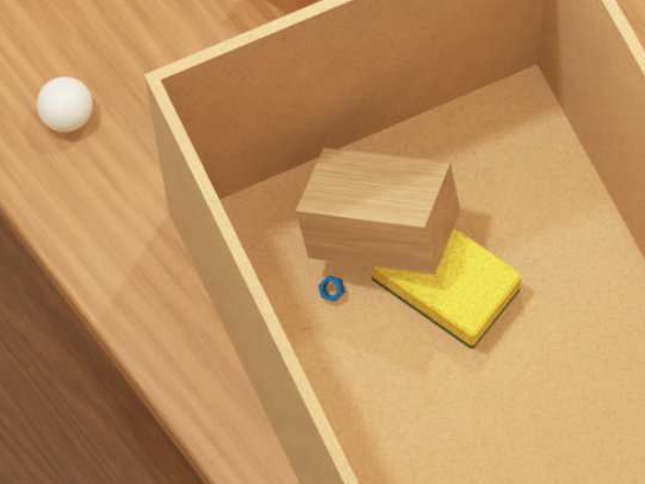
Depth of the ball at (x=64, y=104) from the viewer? The distance between the lens and the ball at (x=64, y=104) is 6.5 feet.
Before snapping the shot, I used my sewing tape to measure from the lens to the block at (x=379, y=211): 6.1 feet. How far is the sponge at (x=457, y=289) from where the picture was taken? Measured from the camera, the sponge at (x=457, y=289) is 6.2 feet away.
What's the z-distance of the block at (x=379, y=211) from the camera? The range from the camera to the block at (x=379, y=211) is 6.1 feet.
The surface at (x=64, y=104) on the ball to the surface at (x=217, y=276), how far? Measured in 3D, the distance from the surface at (x=64, y=104) on the ball to the surface at (x=217, y=276) is 0.7 feet.
